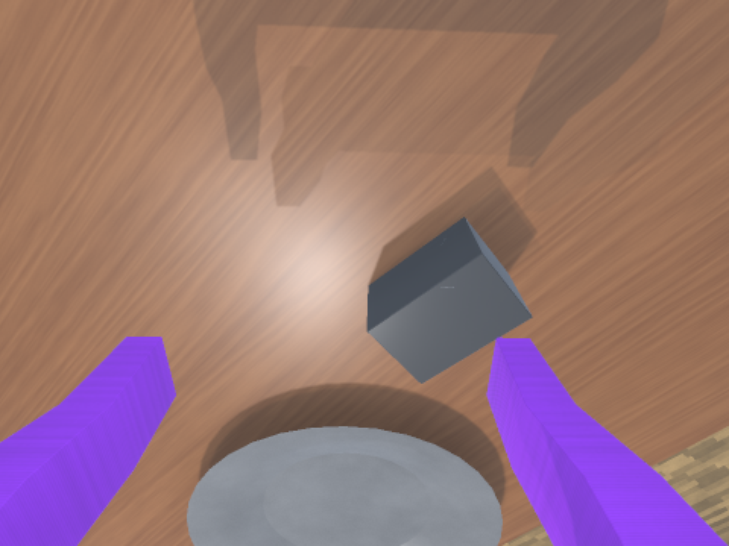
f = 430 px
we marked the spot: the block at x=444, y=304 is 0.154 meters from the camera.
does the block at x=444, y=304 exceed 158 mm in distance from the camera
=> Nope.
